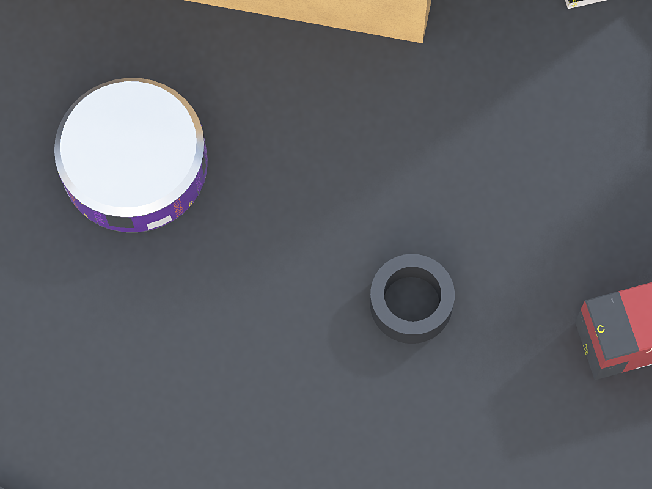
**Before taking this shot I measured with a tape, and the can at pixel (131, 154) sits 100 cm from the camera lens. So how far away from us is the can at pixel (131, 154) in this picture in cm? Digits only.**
100

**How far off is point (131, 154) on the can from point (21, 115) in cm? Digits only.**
9

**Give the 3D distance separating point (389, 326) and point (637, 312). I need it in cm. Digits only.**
14

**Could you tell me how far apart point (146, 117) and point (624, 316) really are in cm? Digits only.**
30

